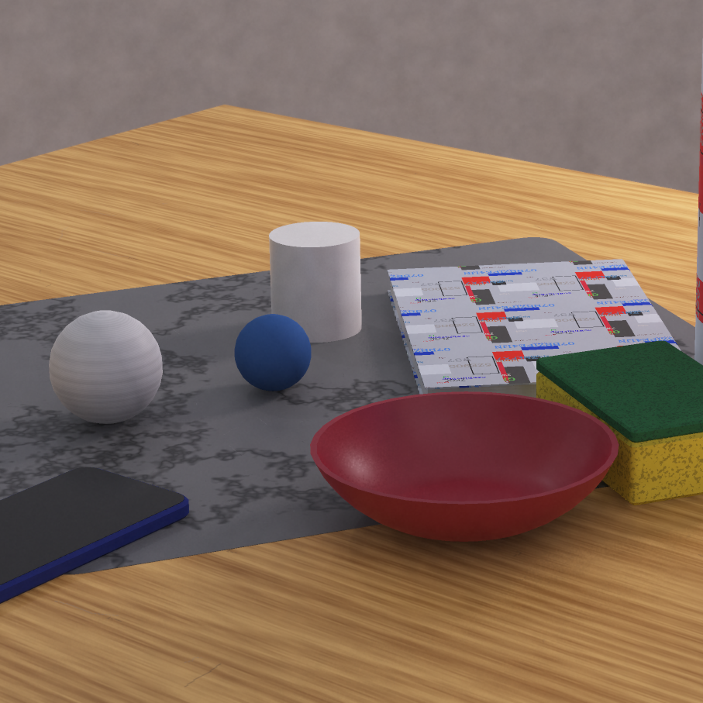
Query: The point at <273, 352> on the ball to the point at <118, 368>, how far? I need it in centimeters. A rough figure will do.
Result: approx. 9 centimetres
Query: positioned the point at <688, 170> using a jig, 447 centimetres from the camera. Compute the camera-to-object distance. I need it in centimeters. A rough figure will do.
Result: 447 centimetres
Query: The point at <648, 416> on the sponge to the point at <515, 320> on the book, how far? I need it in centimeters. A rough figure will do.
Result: approx. 22 centimetres
